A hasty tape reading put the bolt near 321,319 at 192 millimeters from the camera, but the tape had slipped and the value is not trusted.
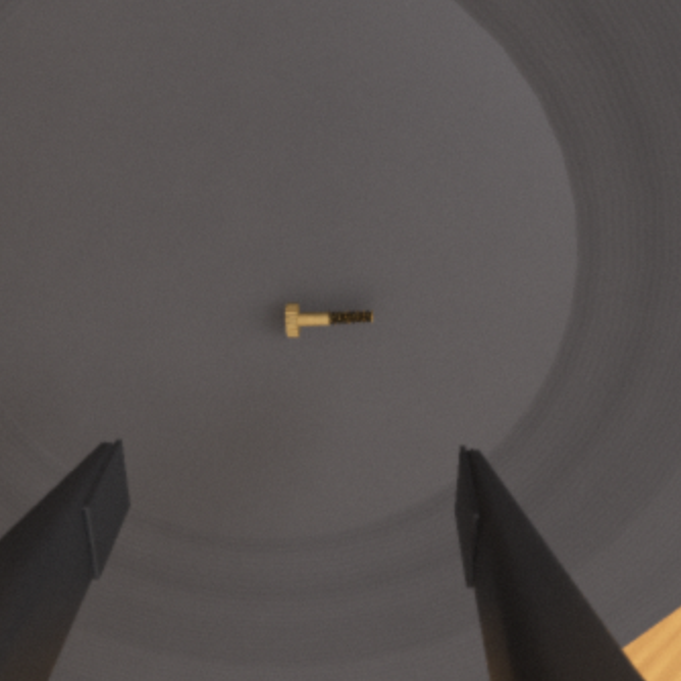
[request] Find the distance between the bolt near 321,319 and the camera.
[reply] 162 millimeters
